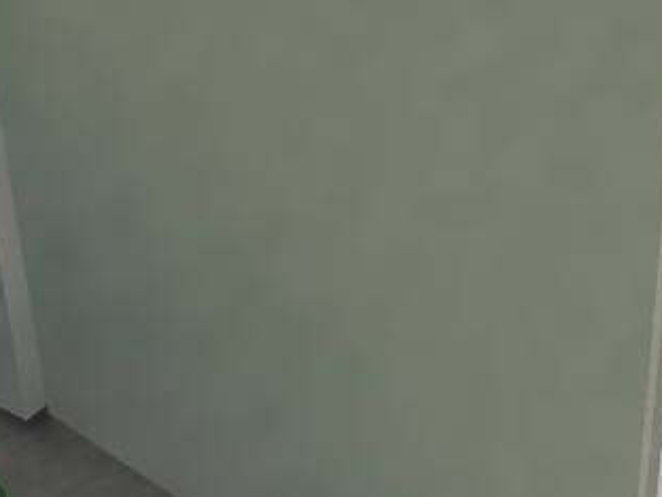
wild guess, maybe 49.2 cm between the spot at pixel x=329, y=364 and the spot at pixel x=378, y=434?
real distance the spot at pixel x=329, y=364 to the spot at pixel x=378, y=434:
2.6 cm
